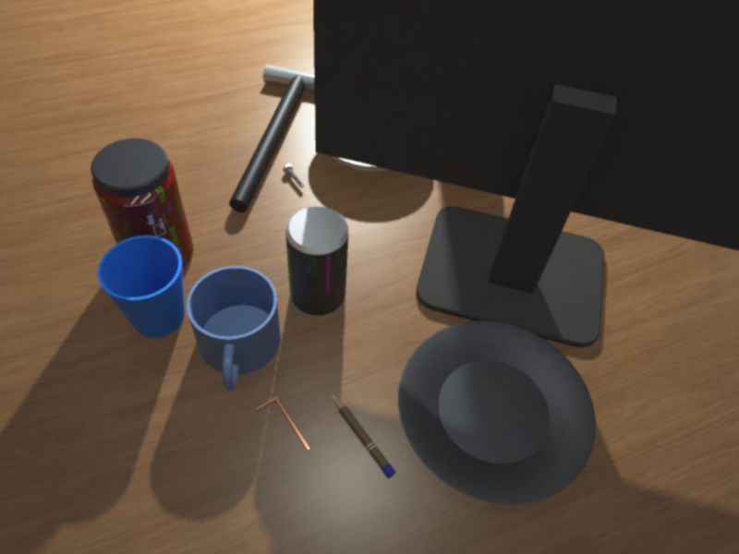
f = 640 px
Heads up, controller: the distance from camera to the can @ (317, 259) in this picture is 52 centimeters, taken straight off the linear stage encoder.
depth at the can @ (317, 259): 52 centimeters
